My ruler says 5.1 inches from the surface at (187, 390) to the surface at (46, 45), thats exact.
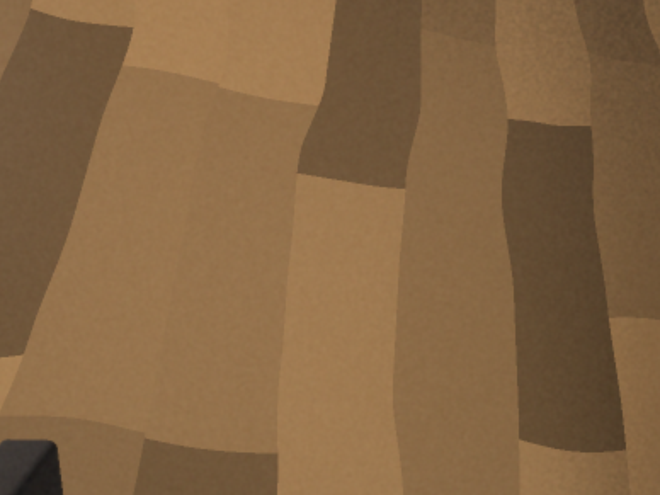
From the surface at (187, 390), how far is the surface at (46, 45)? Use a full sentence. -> The 3D distance between the surface at (187, 390) and the surface at (46, 45) comes to 5.1 inches.
